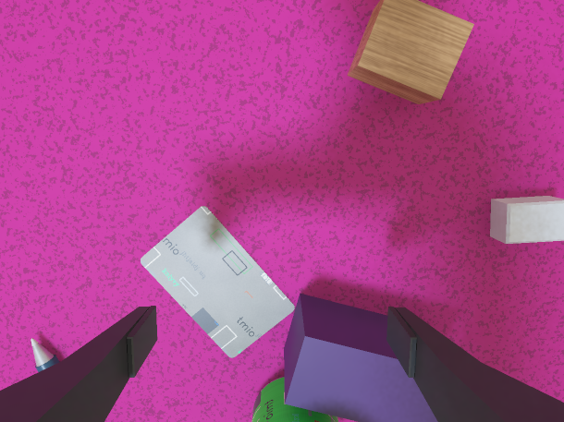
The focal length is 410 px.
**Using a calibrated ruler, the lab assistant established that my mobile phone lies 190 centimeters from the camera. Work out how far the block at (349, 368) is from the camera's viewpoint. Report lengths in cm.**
It's roughly 20 centimeters from the lens.

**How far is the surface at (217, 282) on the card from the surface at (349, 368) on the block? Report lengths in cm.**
The distance is about 9 centimeters.

